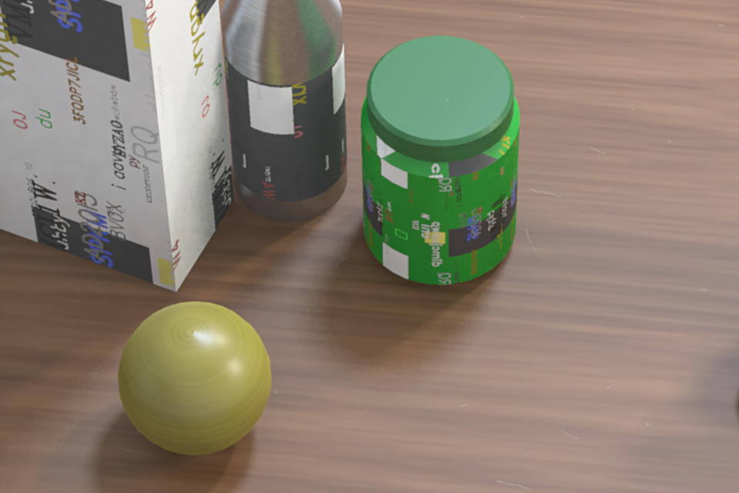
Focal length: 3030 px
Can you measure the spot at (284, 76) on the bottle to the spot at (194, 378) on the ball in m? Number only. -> 0.15
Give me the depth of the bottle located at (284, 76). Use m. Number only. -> 1.34
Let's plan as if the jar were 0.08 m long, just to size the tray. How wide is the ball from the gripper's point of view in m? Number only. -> 0.07
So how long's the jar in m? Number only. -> 0.12
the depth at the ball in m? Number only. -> 1.29
